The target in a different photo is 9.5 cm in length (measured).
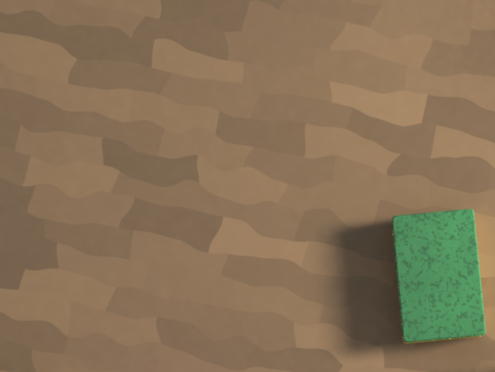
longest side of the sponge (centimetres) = 10.1
